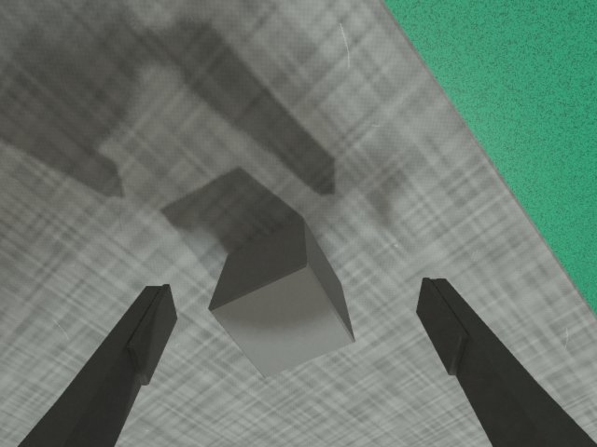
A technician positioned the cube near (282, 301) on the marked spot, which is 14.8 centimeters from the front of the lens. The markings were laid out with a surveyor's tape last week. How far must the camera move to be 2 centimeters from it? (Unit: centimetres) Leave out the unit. 12.8
